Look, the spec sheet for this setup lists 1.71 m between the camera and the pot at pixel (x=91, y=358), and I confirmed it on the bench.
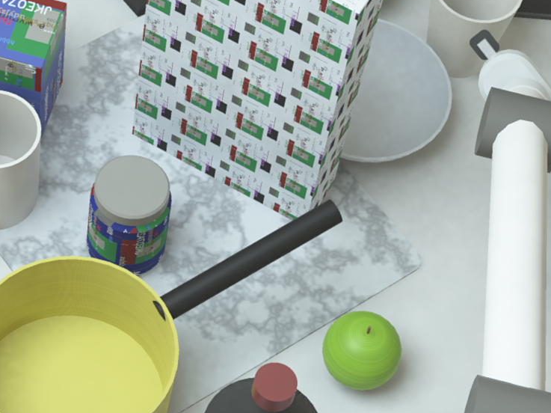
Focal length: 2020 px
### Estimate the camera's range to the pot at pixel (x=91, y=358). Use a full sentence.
The range from the camera to the pot at pixel (x=91, y=358) is 1.71 m.

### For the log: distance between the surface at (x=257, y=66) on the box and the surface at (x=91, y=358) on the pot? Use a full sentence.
A string stretched from the surface at (x=257, y=66) on the box to the surface at (x=91, y=358) on the pot would measure 0.29 m.

